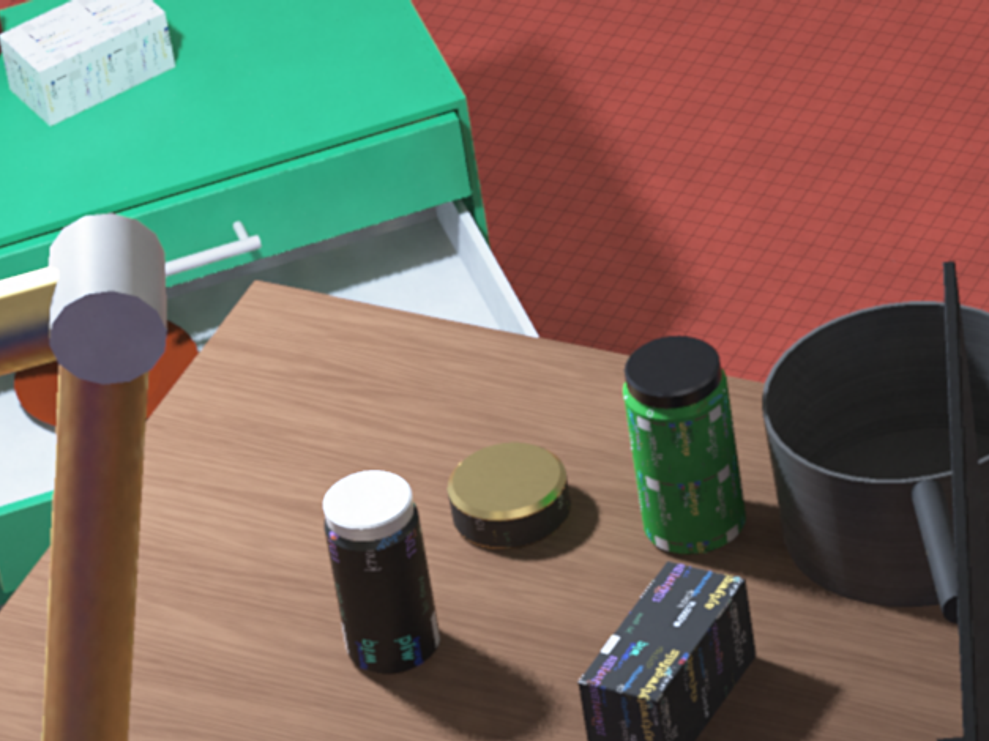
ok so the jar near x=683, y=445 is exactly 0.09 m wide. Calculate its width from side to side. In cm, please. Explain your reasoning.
Actual span = 9.0 cm (from the question)
There's nothing to calculate: the width is 9.0 cm.
